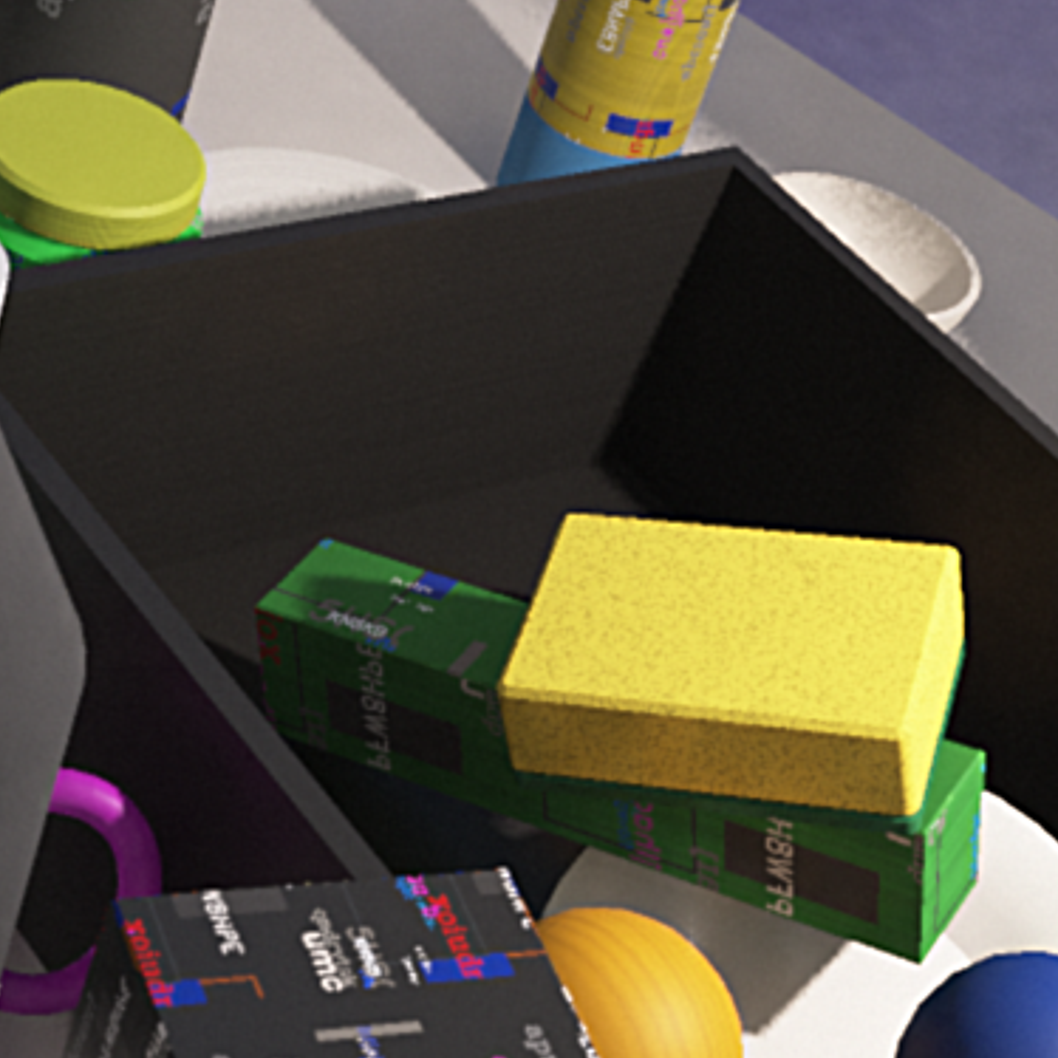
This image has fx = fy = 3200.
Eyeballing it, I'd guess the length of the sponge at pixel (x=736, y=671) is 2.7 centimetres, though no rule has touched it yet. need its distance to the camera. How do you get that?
Actual span ~ 10.7 cm
Endpoints: (515, 643), (950, 694)
Apparent span = sqrt((950 - 515)**2 + (694 - 643)**2) = 438 px
Distance from the camera = focal length * actual span / apparent span = 3200 * 10.7 / 438 = 78.2 cm
